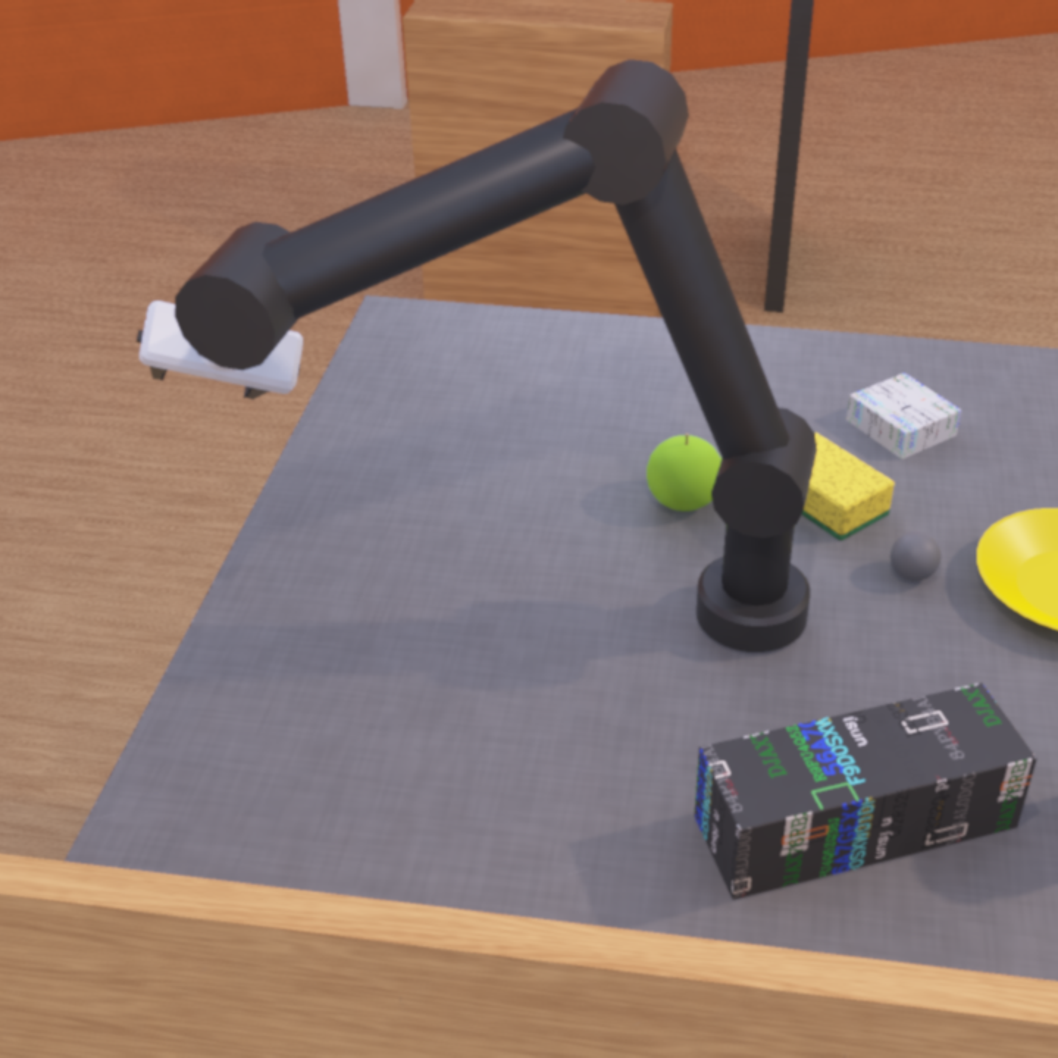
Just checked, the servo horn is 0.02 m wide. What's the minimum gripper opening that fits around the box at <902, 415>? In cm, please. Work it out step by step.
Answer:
Distance ≈ 131.0 cm
Edges: (864, 390), (941, 441)
Apparent span = √((941 − 864)² + (441 − 390)²) = 92 px
Focal length ≈ 1450 px
Real span = distance × apparent span / focal length = 131.0 × 92 / 1450 = 8.3 cm
